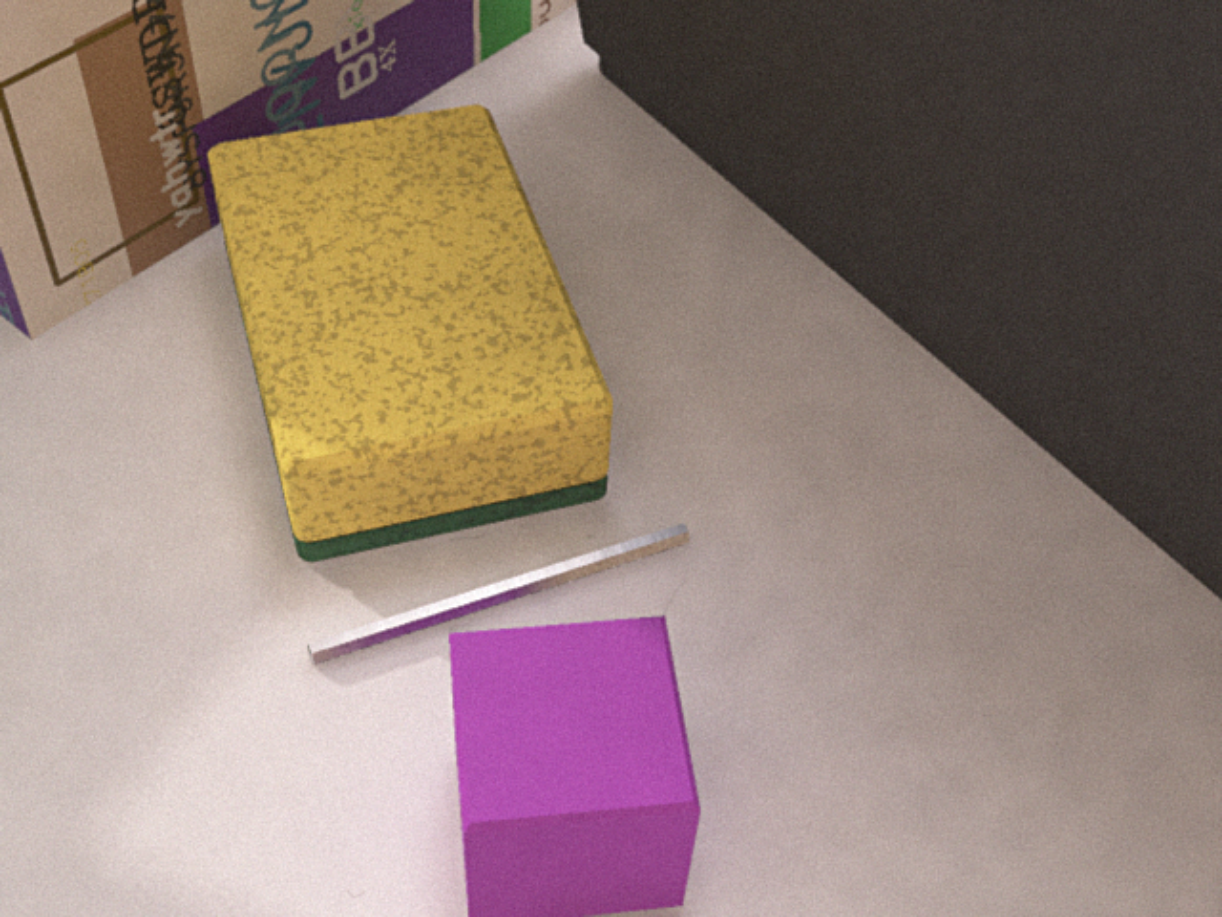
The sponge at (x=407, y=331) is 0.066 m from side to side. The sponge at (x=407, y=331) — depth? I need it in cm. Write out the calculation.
Real size = 6.6 cm (from the question)
Edge pixels: (251, 357), (565, 287)
Apparent size = √((565 - 251)² + (357 - 287)²) = 322 px
Focal length ≈ 1560 px
Distance = focal length · real size / apparent size = 1560 · 6.6 / 322 = 32.0 cm
